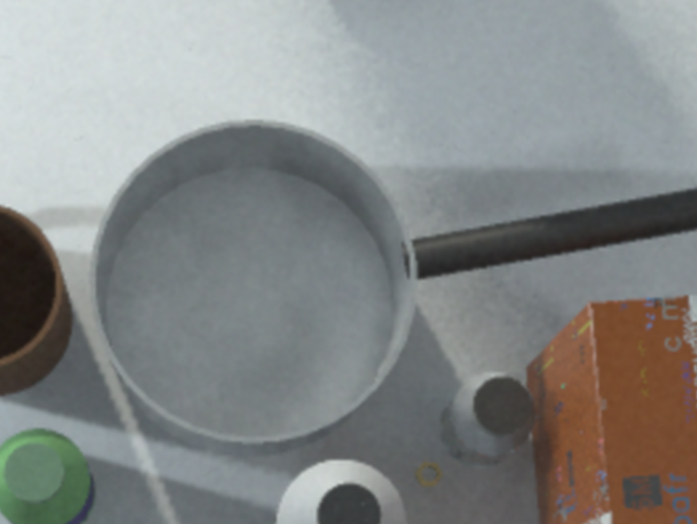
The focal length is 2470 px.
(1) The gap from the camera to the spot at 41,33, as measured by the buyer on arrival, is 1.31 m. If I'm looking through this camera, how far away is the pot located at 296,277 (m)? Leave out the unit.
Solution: 1.29
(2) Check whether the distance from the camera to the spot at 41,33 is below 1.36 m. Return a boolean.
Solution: true
